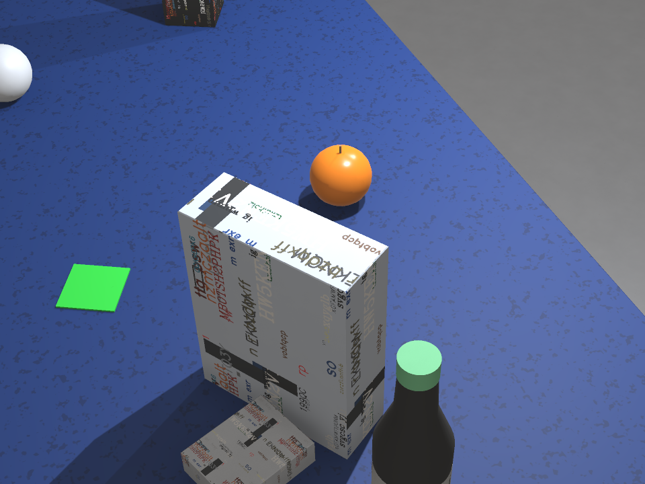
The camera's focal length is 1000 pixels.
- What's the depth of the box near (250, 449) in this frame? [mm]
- 858 millimetres
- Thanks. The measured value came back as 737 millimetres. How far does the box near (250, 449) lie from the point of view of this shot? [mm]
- 737 millimetres
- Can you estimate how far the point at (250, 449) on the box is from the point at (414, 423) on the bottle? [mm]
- 185 millimetres
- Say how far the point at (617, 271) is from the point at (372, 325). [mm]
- 1216 millimetres
